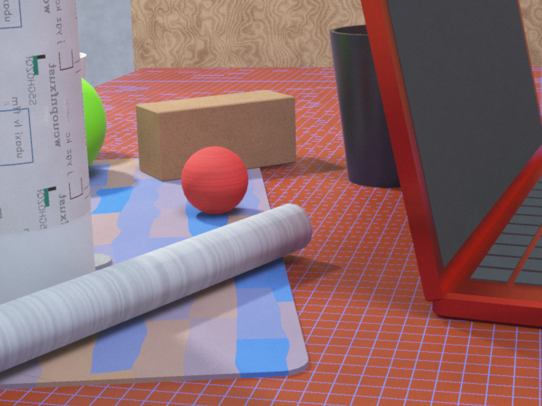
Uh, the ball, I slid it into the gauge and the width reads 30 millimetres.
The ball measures 30 millimetres across.
